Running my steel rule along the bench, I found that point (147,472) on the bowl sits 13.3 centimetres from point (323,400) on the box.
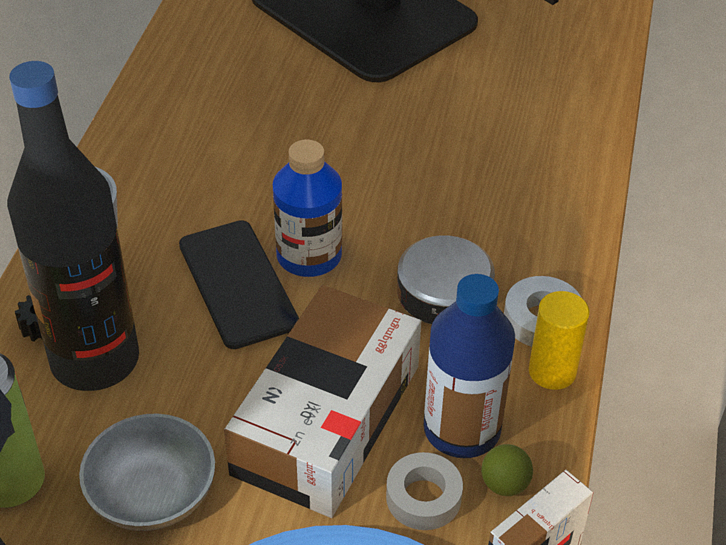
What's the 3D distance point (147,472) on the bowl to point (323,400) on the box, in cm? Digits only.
13.3
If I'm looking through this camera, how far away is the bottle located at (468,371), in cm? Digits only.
82.6
